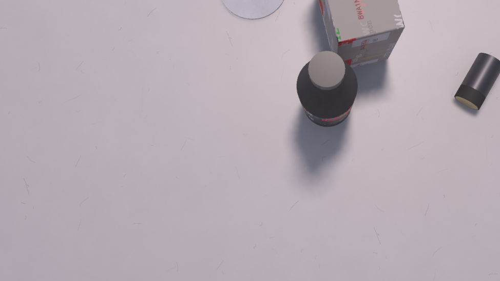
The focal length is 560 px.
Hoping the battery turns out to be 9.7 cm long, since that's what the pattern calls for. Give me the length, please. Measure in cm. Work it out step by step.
Depth ≈ 66.1 cm
Opposite edges: (465, 105), (492, 56)
Size in pixels = √((492 - 465)² + (105 - 56)²) = 56 px
Real size = depth × size in pixels / focal length = 66.1 × 56 / 560 = 6.6 cm
